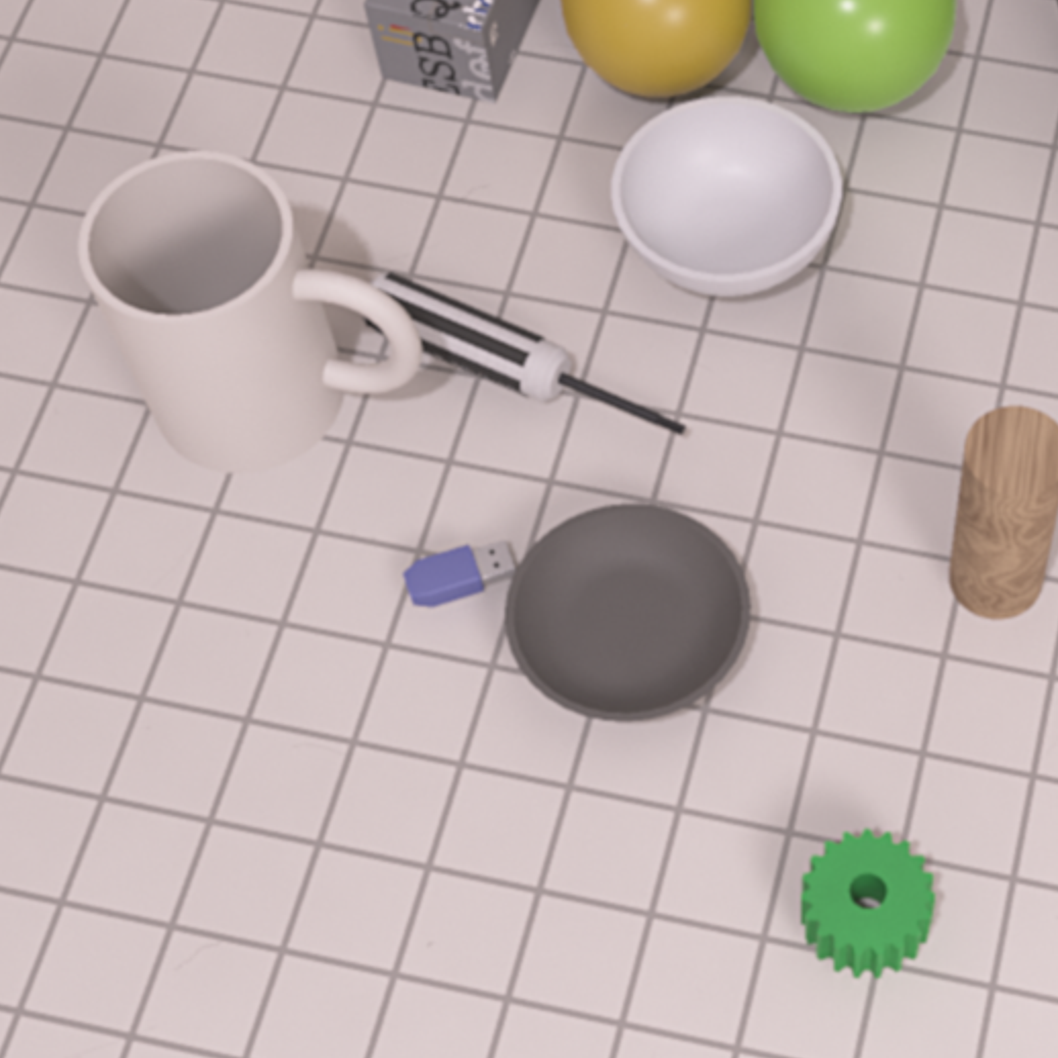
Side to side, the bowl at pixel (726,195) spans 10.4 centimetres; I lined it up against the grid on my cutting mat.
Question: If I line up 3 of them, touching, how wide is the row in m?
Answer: 0.312 m

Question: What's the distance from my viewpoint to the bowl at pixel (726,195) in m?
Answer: 1.038 m

